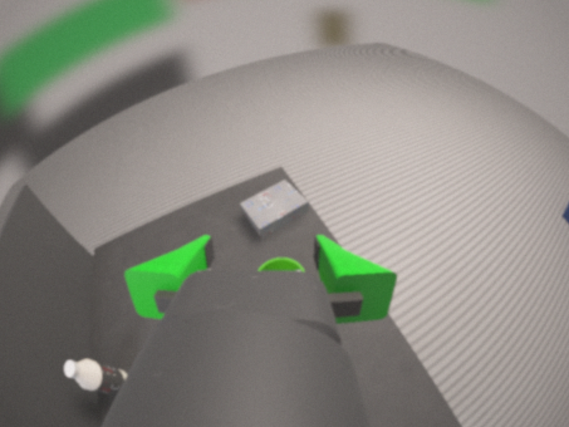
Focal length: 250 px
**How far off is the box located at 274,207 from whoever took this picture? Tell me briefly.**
About 0.562 m.

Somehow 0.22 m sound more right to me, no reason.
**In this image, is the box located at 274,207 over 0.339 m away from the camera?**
Yes.

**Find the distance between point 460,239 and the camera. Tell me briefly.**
It's about 1.194 m away.

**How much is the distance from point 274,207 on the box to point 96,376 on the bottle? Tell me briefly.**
That's roughly 0.506 m.

